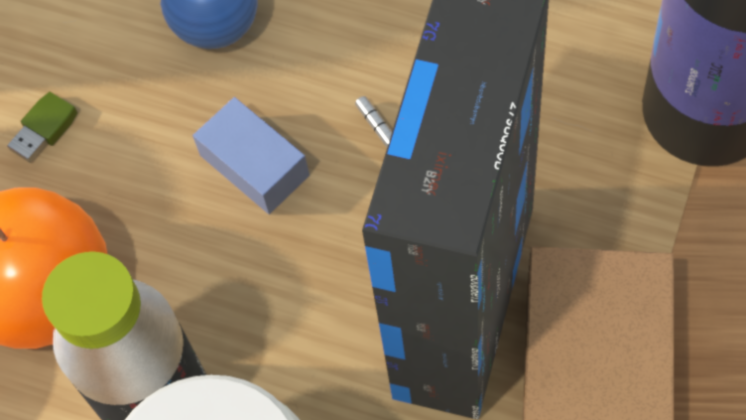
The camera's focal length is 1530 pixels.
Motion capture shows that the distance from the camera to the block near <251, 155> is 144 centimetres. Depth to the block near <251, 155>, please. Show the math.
Depth = 144.0 cm (given)
So the depth is 144.0 cm.
